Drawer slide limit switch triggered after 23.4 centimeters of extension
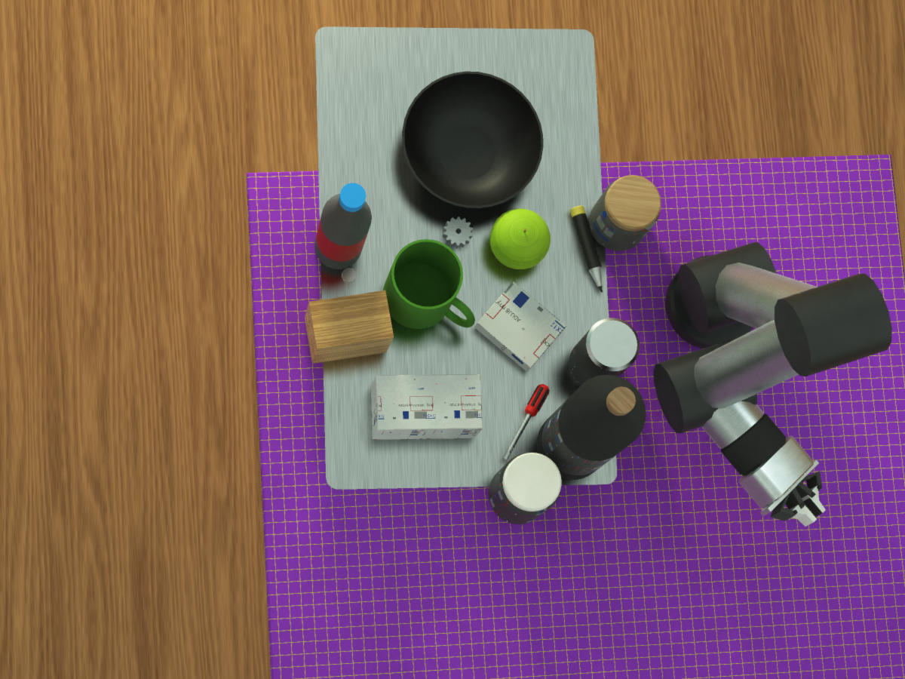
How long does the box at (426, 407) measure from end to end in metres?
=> 0.13 meters.
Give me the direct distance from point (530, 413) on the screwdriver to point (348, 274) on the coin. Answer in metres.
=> 0.29 meters.
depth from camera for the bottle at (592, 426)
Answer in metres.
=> 2.36 meters.
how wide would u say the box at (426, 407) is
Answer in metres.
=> 0.08 meters.
